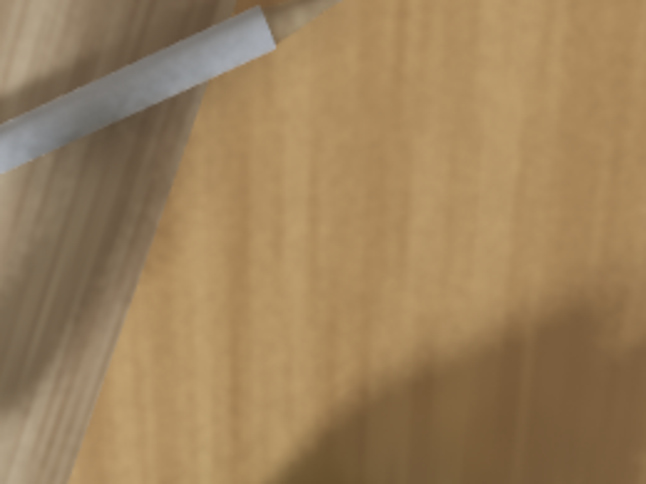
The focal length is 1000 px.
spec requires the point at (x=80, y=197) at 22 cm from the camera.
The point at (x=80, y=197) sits 17 cm from the camera.
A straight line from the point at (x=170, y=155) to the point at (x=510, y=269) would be 6 cm long.
